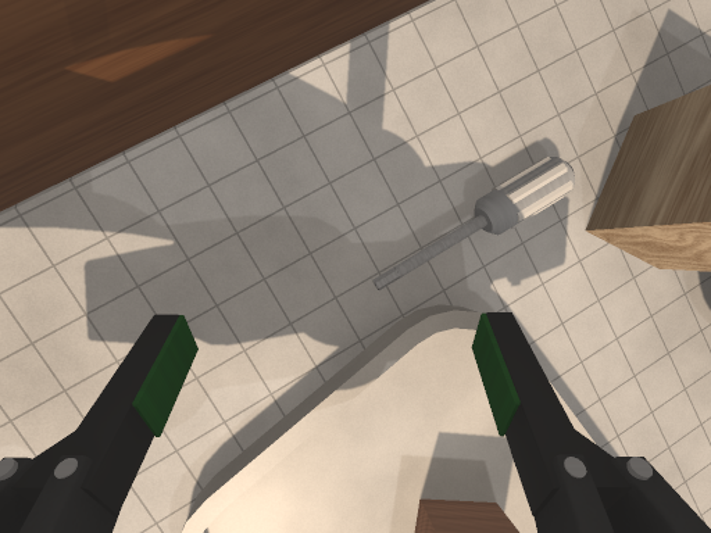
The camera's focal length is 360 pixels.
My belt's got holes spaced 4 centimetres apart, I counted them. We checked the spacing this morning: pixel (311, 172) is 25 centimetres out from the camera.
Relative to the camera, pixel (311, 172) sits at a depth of 25 centimetres.
